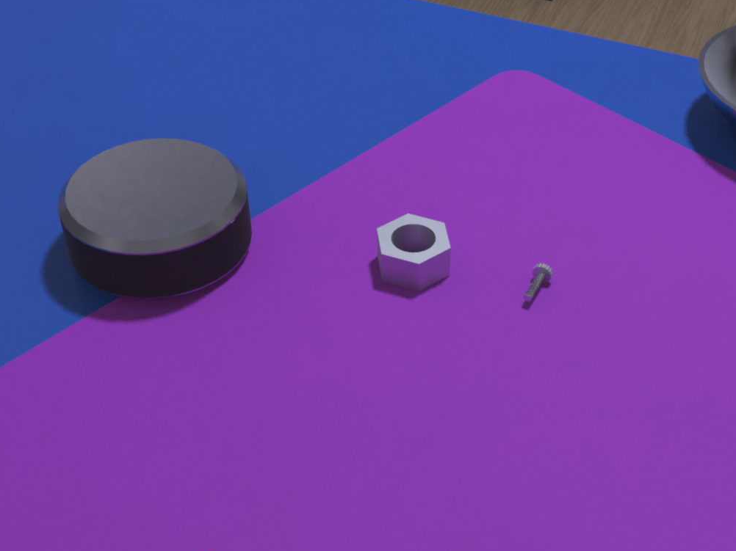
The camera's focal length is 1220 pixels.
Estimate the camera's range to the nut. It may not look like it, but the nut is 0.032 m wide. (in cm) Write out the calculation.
True size = 3.2 cm (from the question)
Opposite edges: (377, 252), (449, 252)
Size in pixels = 449 − 377 = 72 px
Distance from the camera = focal length × true size / size in pixels = 1220 × 3.2 / 72 = 54.2 cm
